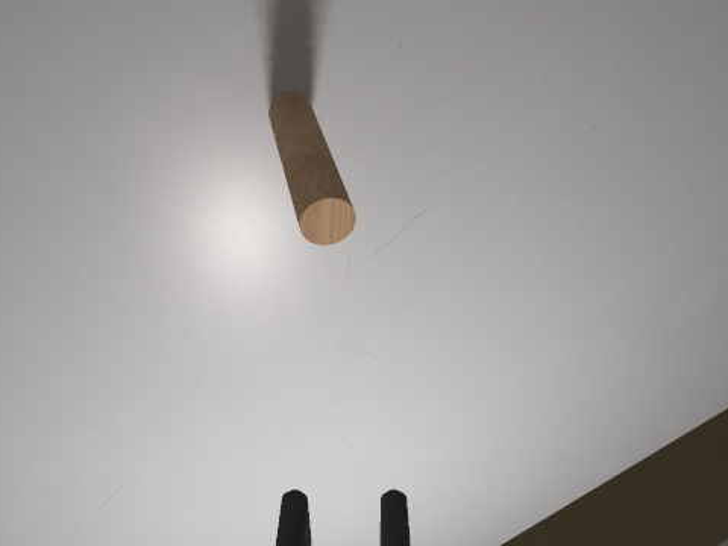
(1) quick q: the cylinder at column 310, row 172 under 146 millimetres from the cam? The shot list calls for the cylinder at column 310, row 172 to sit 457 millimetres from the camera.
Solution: No
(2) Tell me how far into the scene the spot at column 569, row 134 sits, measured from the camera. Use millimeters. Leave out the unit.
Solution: 314
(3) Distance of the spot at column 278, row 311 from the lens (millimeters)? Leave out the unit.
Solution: 348
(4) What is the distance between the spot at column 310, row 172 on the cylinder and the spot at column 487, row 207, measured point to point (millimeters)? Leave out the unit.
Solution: 155
